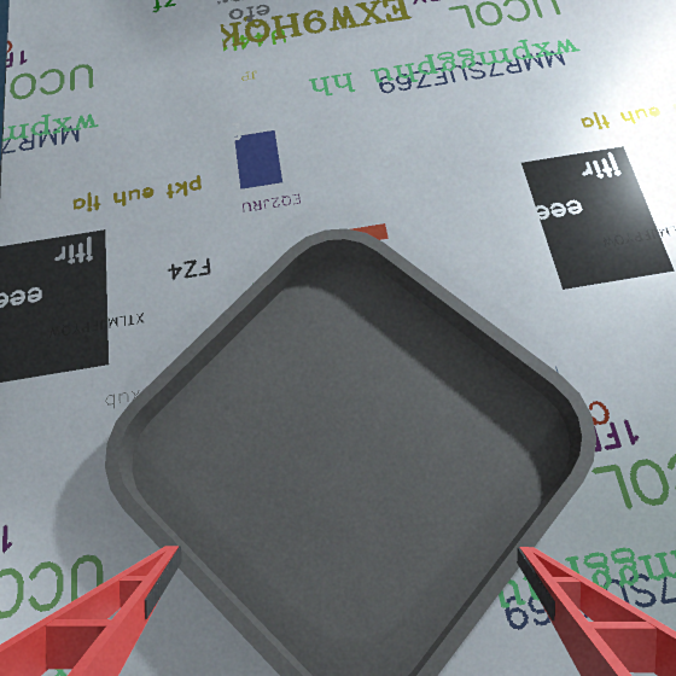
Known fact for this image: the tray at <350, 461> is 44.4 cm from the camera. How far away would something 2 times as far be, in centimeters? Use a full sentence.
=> That comes to 88.8 cm.
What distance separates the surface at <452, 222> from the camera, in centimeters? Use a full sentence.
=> The surface at <452, 222> is at a depth of 51.7 cm.
